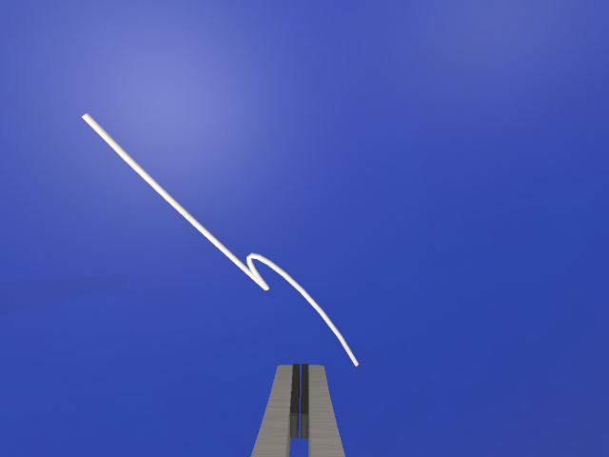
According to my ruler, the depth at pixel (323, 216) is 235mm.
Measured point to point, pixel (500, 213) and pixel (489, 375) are 207mm apart.
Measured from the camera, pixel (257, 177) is 214mm away.
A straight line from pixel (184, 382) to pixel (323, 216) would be 201mm long.
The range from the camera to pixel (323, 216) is 235mm.
